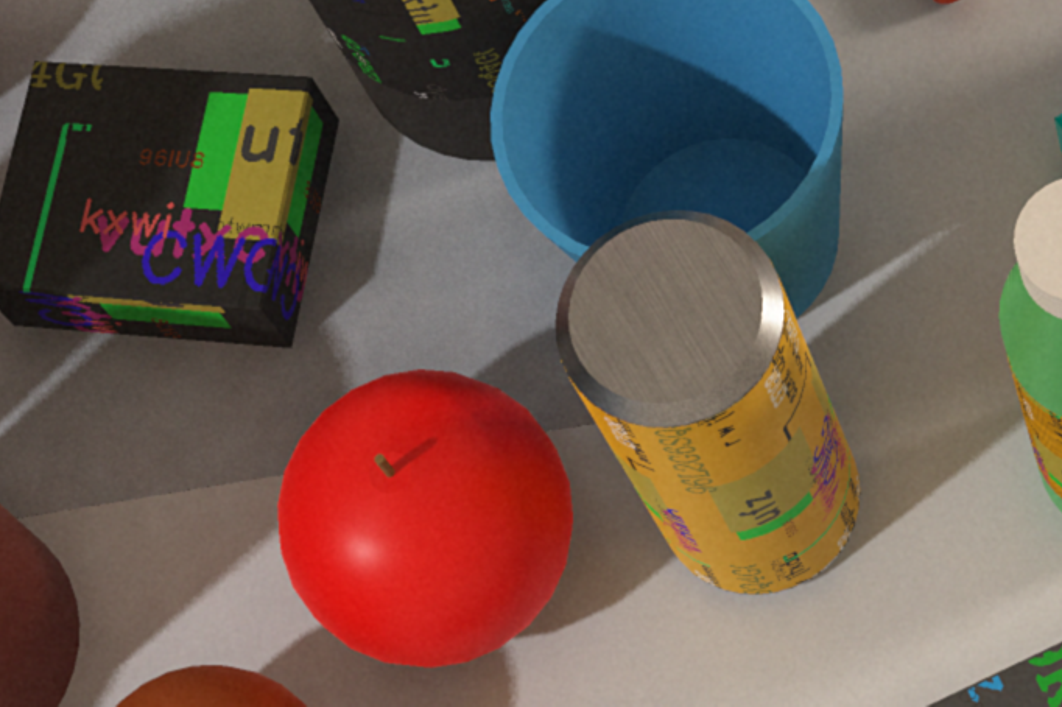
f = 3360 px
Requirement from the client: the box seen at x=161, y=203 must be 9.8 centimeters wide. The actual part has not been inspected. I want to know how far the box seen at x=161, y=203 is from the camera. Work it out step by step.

True size ≈ 8.9 cm
Opposite edges: (2, 188), (318, 214)
Size in pixels = √((318 - 2)² + (214 - 188)²) = 317 px
Depth = focal length × true size / size in pixels = 3360 × 8.9 / 317 = 94.3 cm
